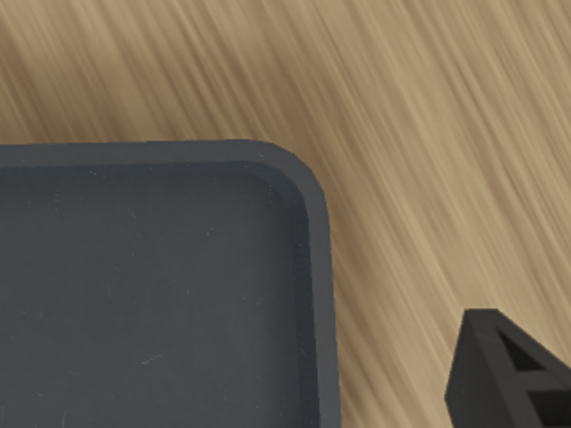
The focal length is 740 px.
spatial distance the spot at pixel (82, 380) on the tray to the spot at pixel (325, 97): 12 centimeters
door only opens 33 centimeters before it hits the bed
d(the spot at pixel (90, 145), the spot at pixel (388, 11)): 12 centimeters
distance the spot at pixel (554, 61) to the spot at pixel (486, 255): 8 centimeters
